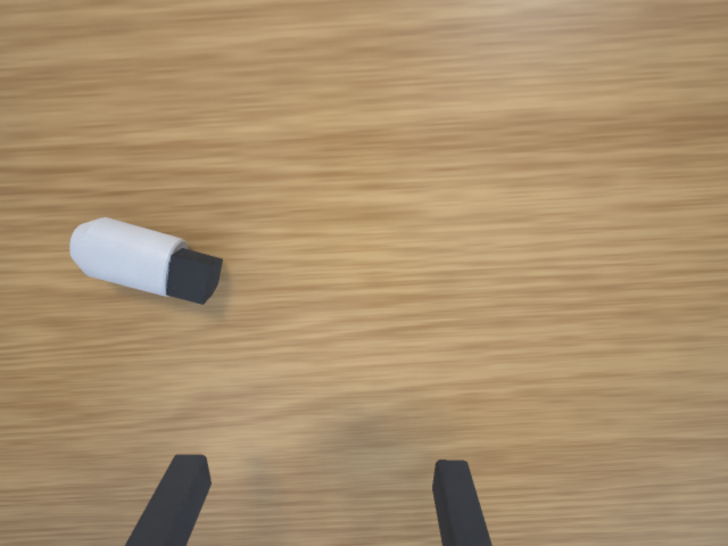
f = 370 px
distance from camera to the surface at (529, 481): 18.5 centimeters
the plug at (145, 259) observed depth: 12.3 centimeters
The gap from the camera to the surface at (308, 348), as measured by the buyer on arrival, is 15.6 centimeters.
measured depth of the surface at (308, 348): 15.6 centimeters
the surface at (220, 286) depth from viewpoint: 14.5 centimeters
